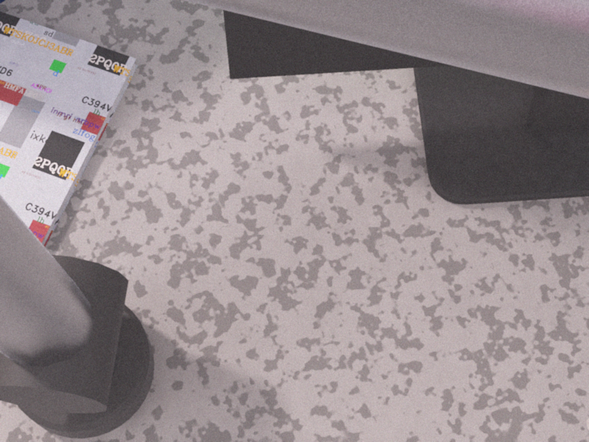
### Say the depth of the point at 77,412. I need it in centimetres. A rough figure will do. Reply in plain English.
The camera depth at the point at 77,412 is 65 cm.

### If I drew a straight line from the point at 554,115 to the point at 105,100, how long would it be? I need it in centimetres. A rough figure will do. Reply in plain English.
As the crow flies, the point at 554,115 to the point at 105,100 is 35 cm.

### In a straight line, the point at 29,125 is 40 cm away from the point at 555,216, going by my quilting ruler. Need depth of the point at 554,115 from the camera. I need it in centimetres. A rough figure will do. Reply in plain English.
Measured from the camera, the point at 554,115 is 73 cm away.

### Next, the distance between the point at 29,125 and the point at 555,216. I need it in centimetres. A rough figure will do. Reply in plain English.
The direct distance between the point at 29,125 and the point at 555,216 works out to 40 cm.

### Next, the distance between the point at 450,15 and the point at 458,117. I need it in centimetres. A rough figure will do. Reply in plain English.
The 3D distance between the point at 450,15 and the point at 458,117 comes to 57 cm.

